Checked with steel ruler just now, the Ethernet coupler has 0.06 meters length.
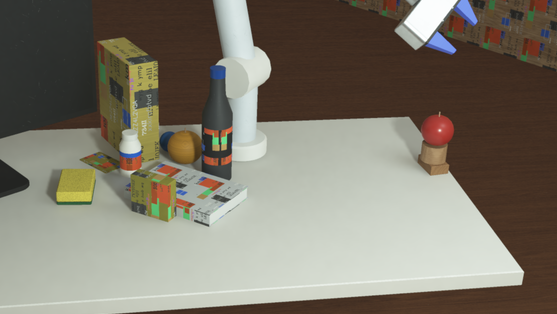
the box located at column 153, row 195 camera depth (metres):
1.71
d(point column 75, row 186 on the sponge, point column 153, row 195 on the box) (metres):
0.17
